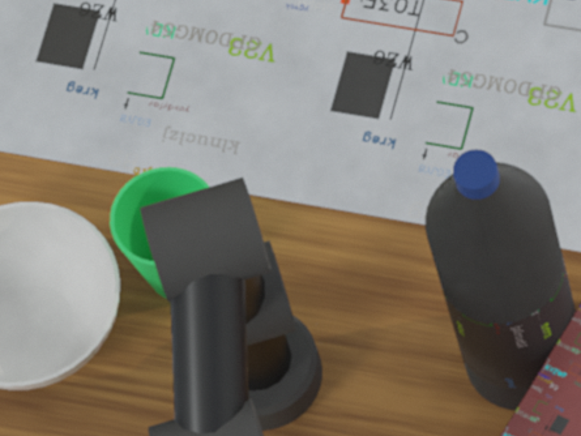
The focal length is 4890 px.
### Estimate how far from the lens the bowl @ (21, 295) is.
About 365 cm.

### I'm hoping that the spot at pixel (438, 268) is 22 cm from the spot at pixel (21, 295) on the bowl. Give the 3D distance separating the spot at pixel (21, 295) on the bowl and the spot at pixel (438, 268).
About 40 cm.

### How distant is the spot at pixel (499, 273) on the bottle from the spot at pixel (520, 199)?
About 5 cm.

